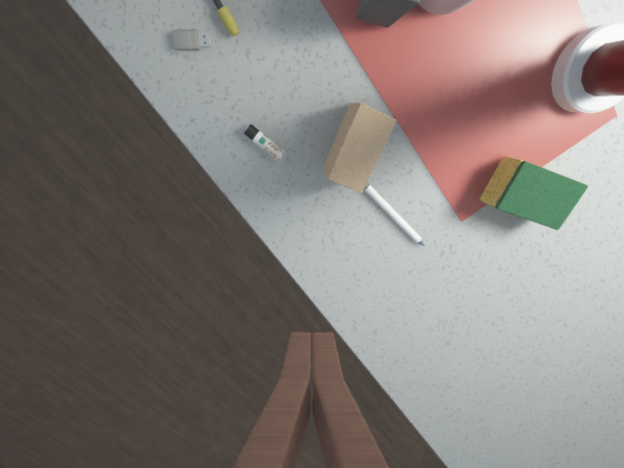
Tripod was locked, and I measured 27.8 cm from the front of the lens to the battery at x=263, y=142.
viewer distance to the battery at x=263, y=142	27.8 cm.
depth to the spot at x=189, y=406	134.9 cm.
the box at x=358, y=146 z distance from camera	24.9 cm.
